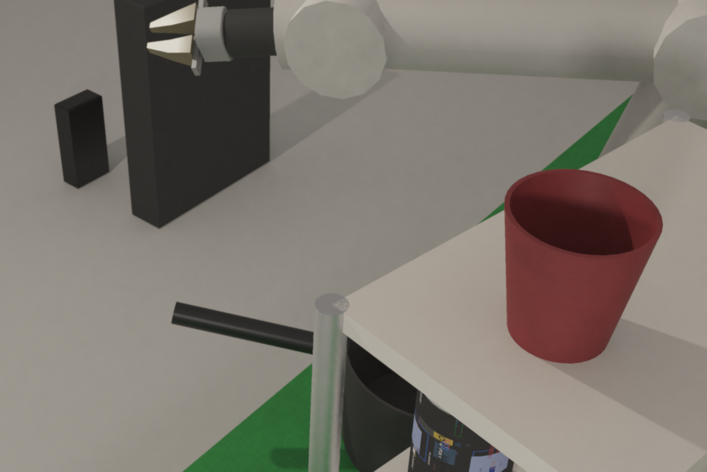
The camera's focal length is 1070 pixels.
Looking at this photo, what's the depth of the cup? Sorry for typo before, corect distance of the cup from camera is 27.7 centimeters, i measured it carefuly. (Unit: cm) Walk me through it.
Depth ≈ 27.7 cm (from the question)
No estimate is needed, so the answer is 27.7 cm.
